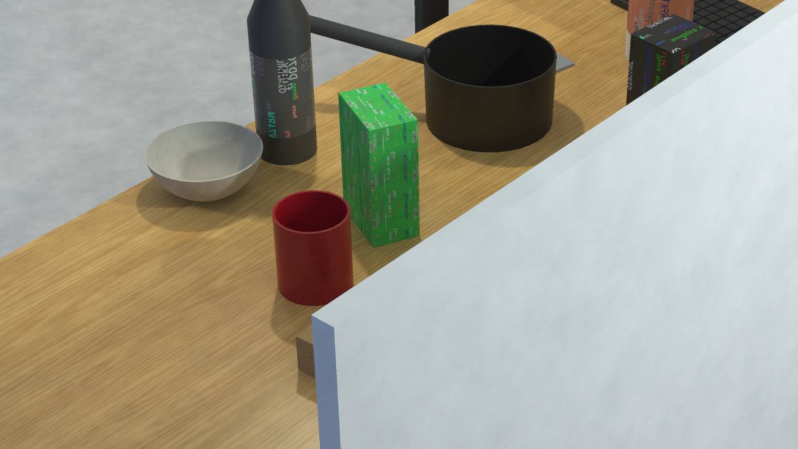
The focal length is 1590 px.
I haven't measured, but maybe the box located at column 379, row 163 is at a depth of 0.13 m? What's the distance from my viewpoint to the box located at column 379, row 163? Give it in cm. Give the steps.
Physical span ≈ 18.5 cm
Edges: (376, 84), (384, 244)
Apparent span = √((384 − 376)² + (244 − 84)²) = 160 px
Distance from the camera = focal length × physical span / apparent span = 1590 × 18.5 / 160 = 183.8 cm
